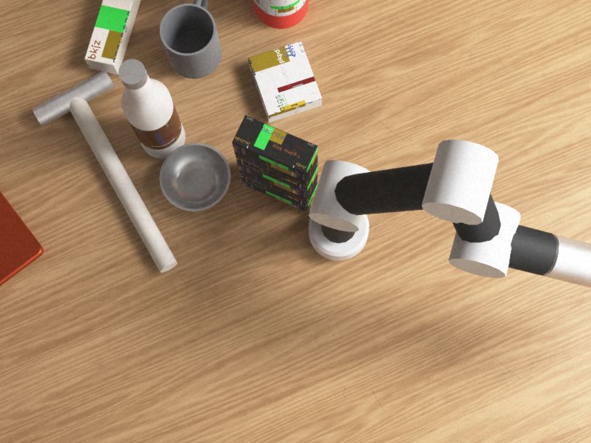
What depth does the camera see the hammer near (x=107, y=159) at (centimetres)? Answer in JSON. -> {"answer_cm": 129.4}
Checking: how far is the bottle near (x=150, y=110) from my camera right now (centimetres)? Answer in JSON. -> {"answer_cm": 116.7}
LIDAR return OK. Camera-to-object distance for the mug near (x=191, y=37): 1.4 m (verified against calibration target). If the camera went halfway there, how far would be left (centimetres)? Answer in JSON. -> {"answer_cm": 70}
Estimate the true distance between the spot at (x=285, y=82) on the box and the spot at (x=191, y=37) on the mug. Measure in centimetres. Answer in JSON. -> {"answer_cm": 15.8}
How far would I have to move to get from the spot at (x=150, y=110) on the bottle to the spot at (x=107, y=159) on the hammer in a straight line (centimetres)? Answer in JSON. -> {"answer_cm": 16.1}
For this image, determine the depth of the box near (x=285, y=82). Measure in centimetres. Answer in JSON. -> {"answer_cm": 135.3}
